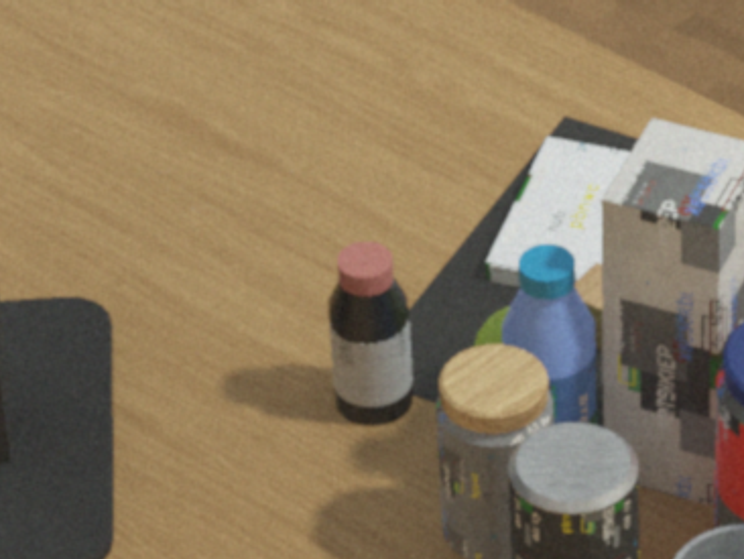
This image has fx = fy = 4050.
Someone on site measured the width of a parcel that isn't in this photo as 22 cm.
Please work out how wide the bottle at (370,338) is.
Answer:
4 cm.
